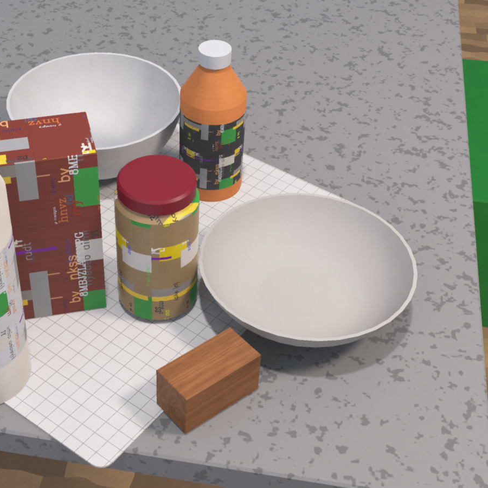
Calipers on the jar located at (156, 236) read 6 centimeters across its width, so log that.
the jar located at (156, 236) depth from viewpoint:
68 centimeters
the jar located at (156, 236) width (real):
6 centimeters
